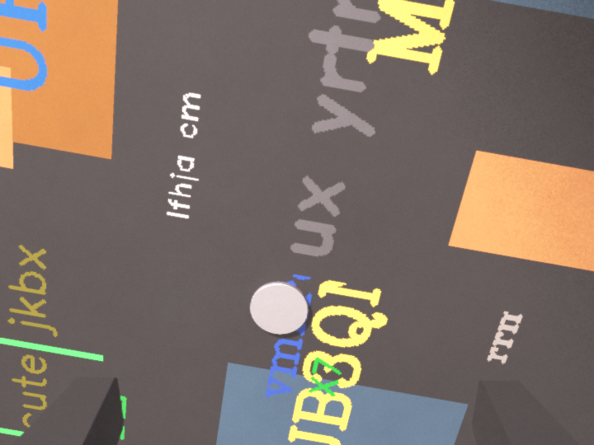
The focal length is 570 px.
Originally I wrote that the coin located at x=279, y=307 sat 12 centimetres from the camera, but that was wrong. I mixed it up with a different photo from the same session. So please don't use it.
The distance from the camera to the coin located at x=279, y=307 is 20 centimetres.
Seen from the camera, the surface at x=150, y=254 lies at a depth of 19.8 centimetres.
